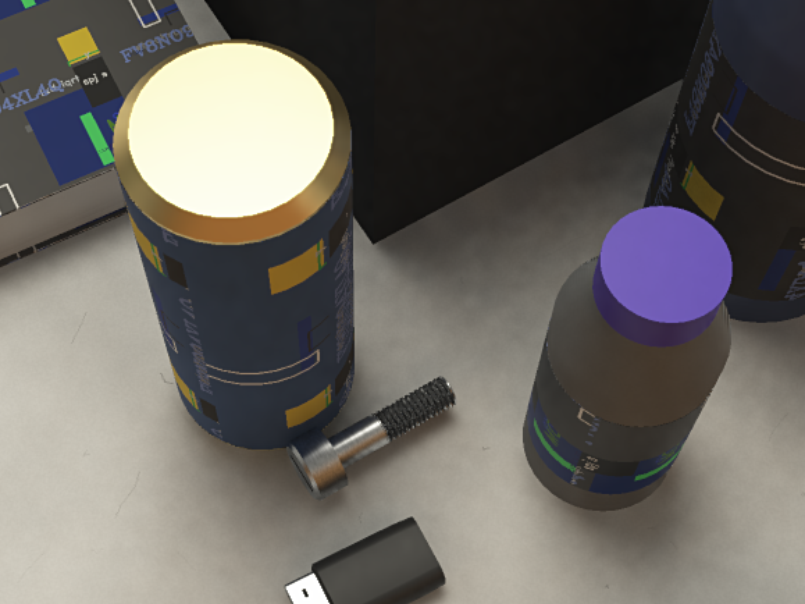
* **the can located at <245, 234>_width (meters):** 0.052
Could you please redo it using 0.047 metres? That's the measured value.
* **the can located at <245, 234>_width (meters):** 0.047
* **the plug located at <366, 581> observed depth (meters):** 0.377
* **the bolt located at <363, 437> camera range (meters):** 0.39
